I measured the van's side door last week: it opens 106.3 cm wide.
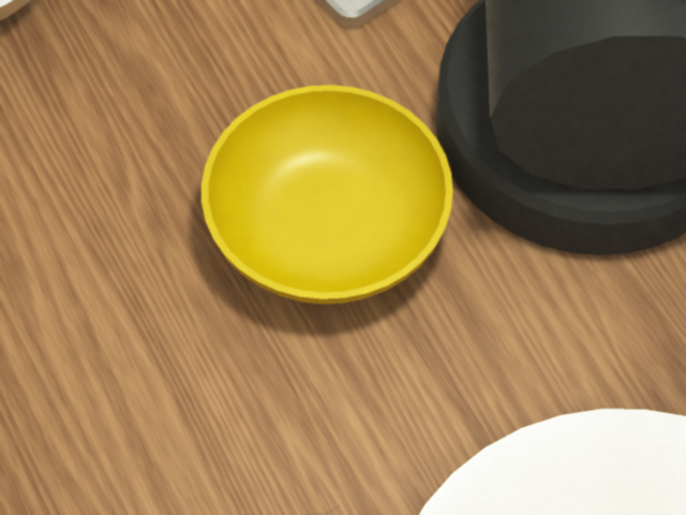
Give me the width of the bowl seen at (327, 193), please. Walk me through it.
Depth ≈ 70.3 cm
Edge pixels: (202, 194), (451, 194)
Span in the image = 451 - 202 = 249 px
Focal length ≈ 1610 px
Physical span = depth * span in the image / focal length = 70.3 * 249 / 1610 = 10.9 cm
